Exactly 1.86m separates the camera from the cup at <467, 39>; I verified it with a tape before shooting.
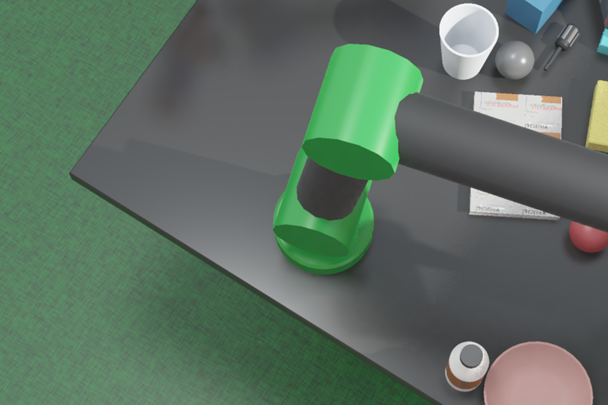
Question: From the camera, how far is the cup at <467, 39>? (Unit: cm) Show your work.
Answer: Distance = 186.0 cm (as stated)
So the depth is 186.0 cm.
